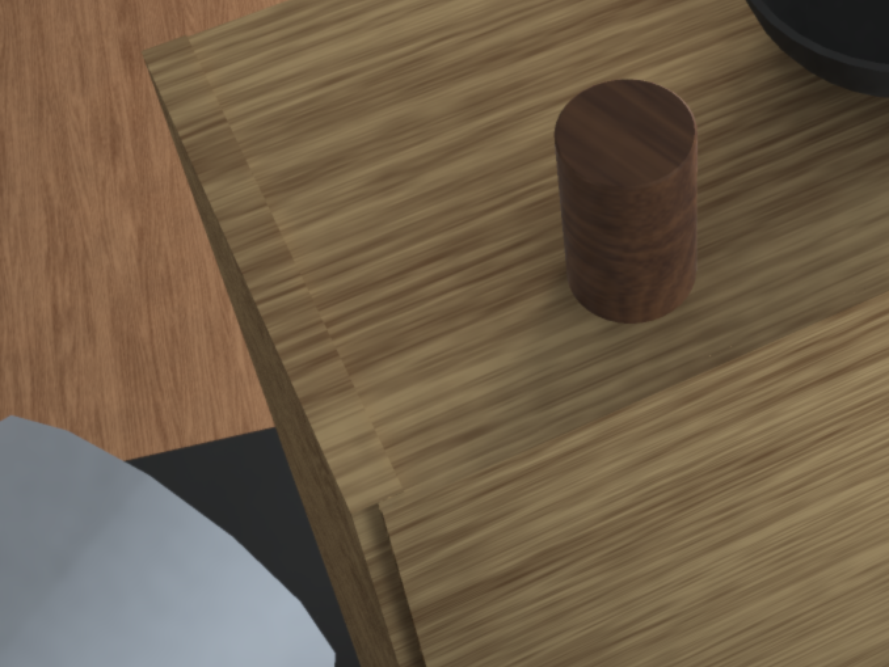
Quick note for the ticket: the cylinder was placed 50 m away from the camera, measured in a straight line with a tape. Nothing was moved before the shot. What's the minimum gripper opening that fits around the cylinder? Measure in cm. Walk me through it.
50 m can't be right, so I'll go by the picture.
Distance from the camera ~ 50.4 cm
Opposite edges: (560, 201), (696, 201)
Apparent span = 696 - 560 = 136 px
Focal length ~ 1840 px
Real span = distance from the camera * apparent span / focal length = 50.4 * 136 / 1840 = 3.7 cm
